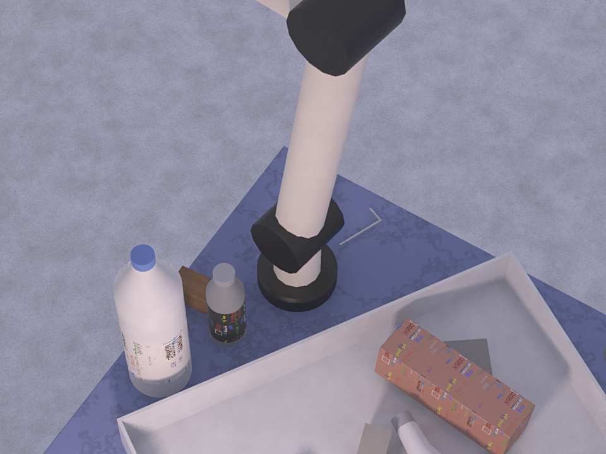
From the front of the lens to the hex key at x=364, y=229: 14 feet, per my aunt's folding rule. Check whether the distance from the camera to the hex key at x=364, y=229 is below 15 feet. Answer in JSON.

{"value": true}

